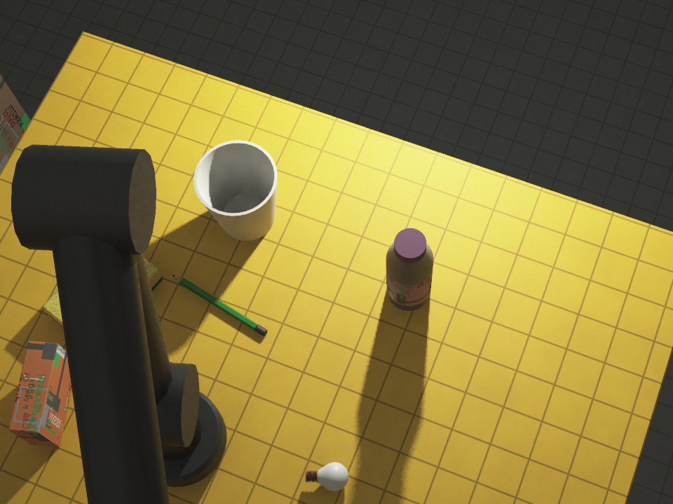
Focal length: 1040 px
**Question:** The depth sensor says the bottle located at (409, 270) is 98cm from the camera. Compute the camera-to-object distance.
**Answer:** No need to estimate: it's 98cm.

